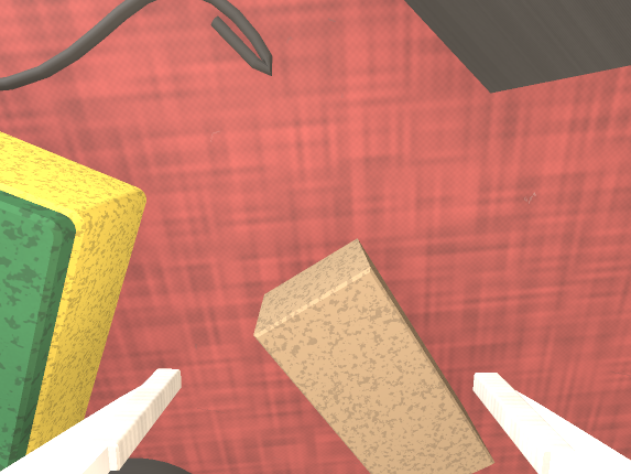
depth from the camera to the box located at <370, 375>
I'd say 9.4 cm.
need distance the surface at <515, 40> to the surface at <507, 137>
It's about 3.7 cm.
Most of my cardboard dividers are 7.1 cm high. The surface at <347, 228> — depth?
That's 10.7 cm.
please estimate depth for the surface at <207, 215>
Somewhere near 10.5 cm.
